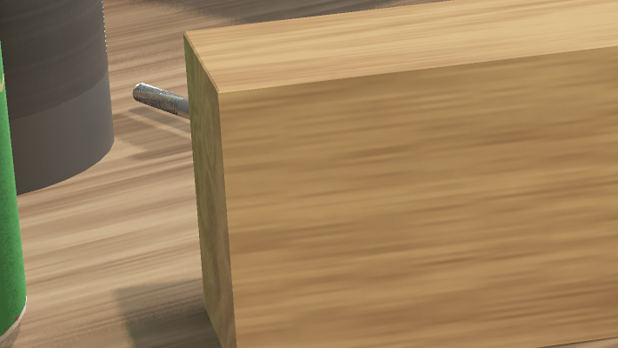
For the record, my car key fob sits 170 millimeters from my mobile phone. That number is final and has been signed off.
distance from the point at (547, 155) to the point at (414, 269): 26 millimeters.
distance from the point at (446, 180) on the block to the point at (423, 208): 5 millimeters.
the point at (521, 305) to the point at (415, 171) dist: 28 millimeters.
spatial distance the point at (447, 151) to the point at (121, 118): 143 millimeters.
